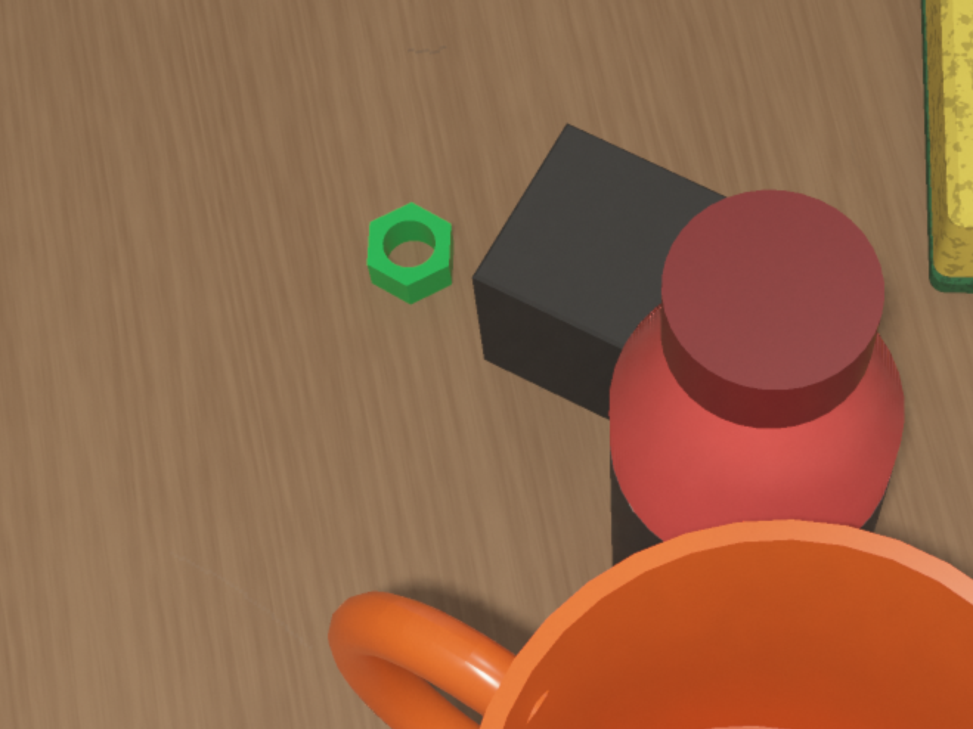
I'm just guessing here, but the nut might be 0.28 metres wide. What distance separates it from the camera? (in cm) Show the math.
True size ≈ 1.6 cm
Endpoints: (368, 253), (452, 253)
Size in pixels = 452 − 368 = 84 px
Focal length ≈ 2150 px
Depth = focal length × true size ÷ size in pixels = 2150 × 1.6 ÷ 84 = 41.0 cm
